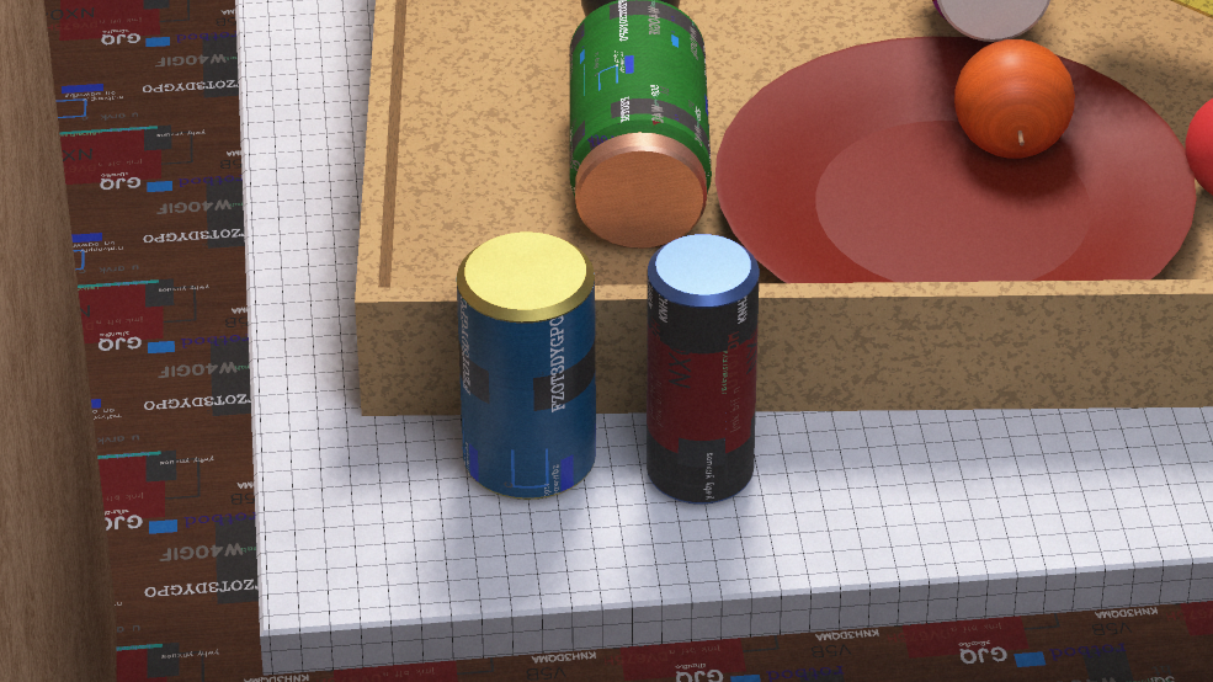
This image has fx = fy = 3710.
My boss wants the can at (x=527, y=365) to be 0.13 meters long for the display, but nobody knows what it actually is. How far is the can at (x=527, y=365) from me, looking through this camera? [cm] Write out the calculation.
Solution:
True size: about 13.3 cm
Opposite edges: (524, 233), (529, 498)
Size in the image = sqrt((529 - 524)^2 + (498 - 233)^2) = 265 px
Depth = focal length * true size / size in the image = 3710 * 13.3 / 265 = 186.2 cm
